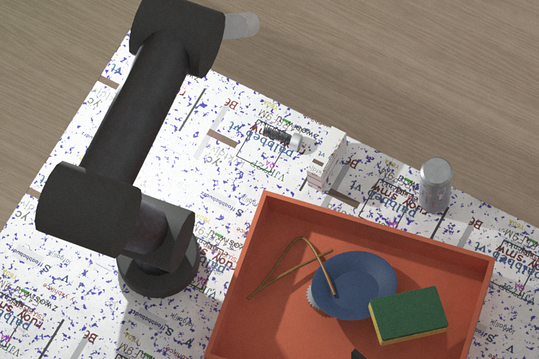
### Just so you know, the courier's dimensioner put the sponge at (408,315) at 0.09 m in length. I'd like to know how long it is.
0.09 m

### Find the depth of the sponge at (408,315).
about 2.26 m

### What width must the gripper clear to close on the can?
about 0.04 m

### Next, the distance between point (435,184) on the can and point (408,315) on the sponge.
about 0.17 m

